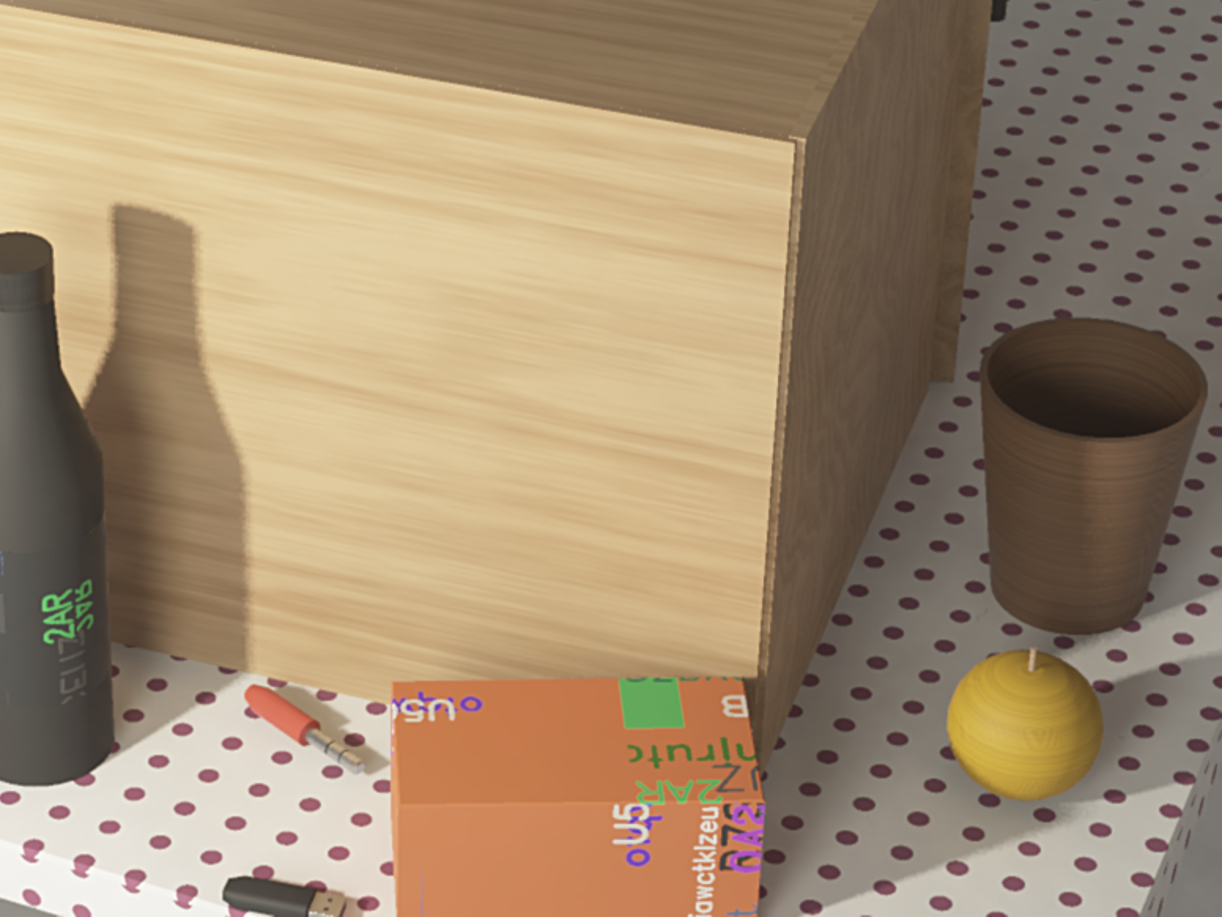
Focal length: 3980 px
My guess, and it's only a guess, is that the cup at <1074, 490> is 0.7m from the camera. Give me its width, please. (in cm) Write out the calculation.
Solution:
Distance from the camera ≈ 161.0 cm
Edges: (985, 475), (1181, 475)
Span in the image = 1181 − 985 = 196 px
True span = distance from the camera × span in the image / focal length = 161.0 × 196 / 3980 = 7.9 cm
